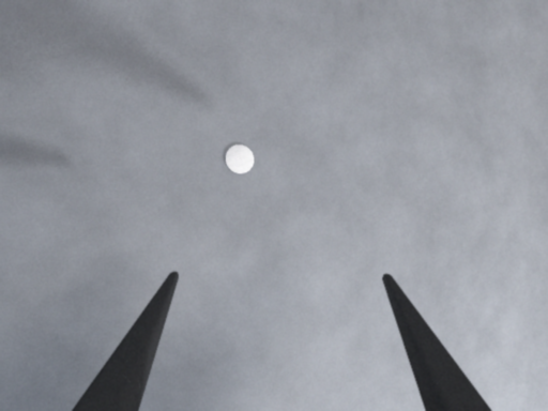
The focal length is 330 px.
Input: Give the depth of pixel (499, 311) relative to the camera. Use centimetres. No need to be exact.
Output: The z-distance from the camera to pixel (499, 311) is 31 cm.
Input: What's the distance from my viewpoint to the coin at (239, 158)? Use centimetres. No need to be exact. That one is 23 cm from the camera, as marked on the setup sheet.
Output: The coin at (239, 158) has a depth from the camera of 23 cm.
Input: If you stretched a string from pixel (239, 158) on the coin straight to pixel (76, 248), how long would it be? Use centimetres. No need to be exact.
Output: A straight line from pixel (239, 158) on the coin to pixel (76, 248) would be 12 cm long.
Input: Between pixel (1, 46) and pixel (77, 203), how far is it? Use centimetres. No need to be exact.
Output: As the crow flies, pixel (77, 203) to pixel (1, 46) is 10 cm.
